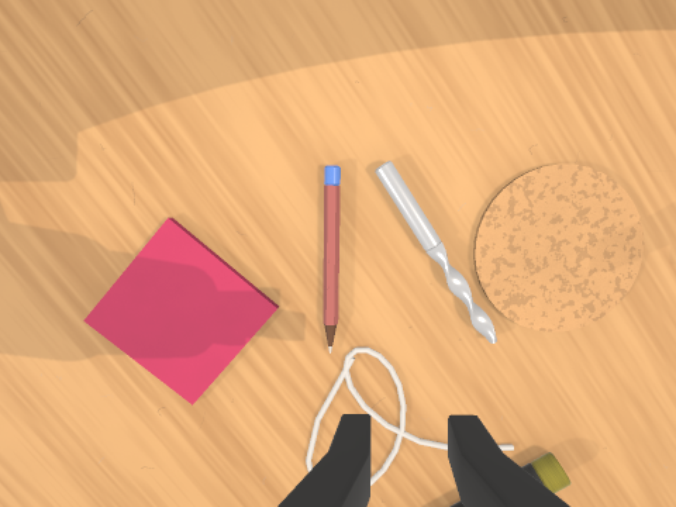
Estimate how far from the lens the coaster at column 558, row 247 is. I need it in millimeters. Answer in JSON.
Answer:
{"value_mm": 203}
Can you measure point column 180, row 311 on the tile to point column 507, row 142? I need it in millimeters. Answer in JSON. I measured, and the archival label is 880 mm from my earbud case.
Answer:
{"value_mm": 197}
